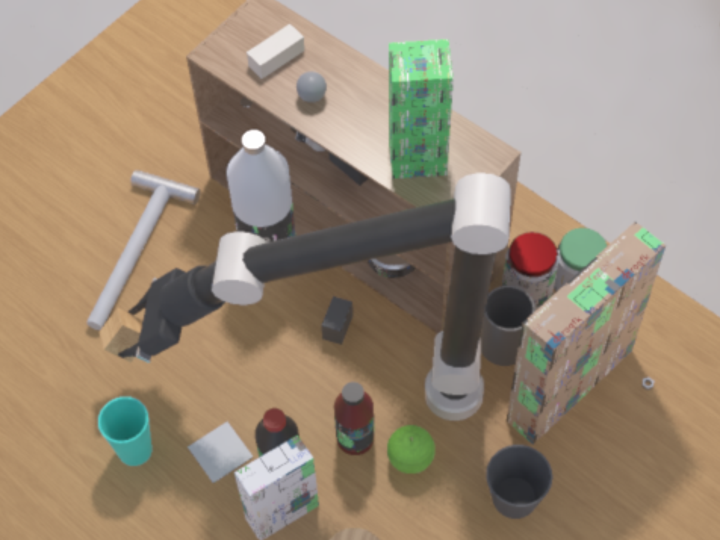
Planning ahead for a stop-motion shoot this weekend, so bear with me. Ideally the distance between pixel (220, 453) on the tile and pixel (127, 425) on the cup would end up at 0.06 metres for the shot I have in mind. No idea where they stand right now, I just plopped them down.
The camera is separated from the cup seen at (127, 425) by 2.05 metres.
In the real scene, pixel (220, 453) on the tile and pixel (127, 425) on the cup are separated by 0.14 metres, point to point.
